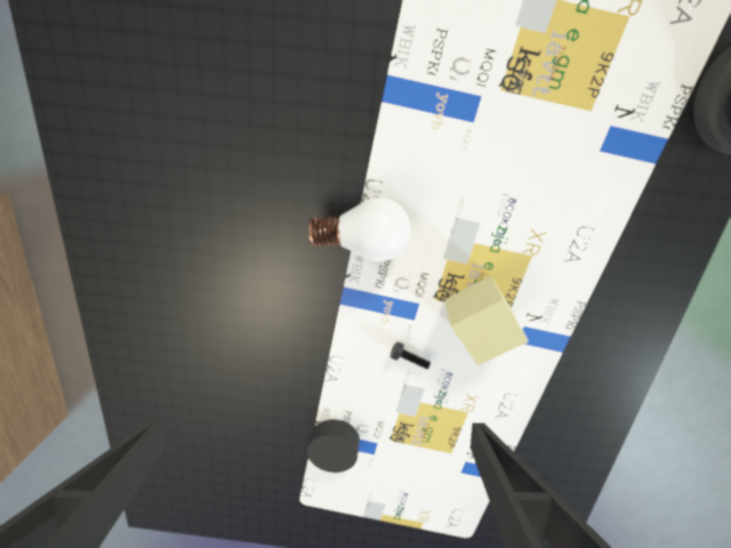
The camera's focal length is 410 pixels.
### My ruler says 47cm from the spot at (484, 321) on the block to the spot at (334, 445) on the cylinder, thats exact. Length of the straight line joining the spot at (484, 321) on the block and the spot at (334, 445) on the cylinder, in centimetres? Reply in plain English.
Straight-line distance, the spot at (484, 321) on the block to the spot at (334, 445) on the cylinder: 47 centimeters.

